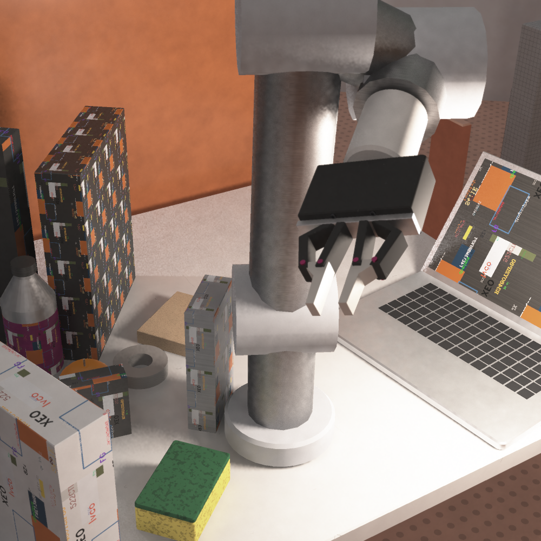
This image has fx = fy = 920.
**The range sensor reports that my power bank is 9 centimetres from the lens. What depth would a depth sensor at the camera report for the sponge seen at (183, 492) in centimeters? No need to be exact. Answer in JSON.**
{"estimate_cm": 97}

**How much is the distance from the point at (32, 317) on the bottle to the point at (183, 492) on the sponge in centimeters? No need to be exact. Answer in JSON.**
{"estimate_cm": 30}

